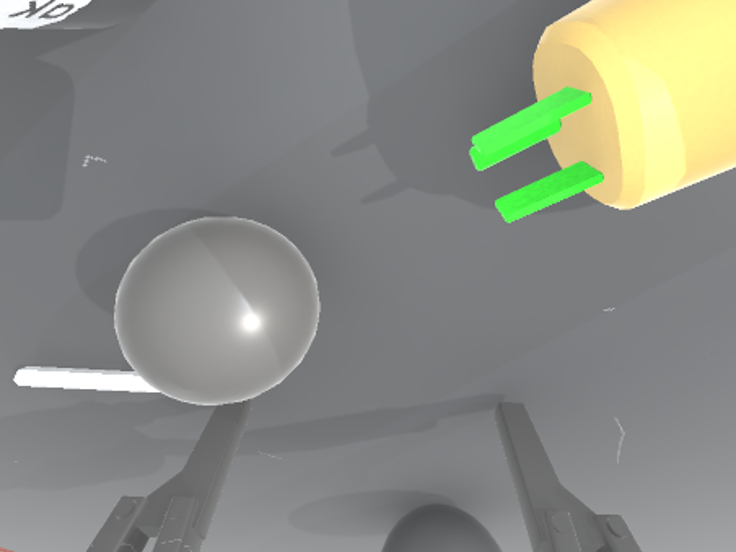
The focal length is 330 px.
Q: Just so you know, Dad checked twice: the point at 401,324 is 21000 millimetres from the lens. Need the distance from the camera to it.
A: 21000 millimetres can't be right. It looks like about 103 millimetres.
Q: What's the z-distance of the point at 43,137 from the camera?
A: Looks like 72 millimetres.
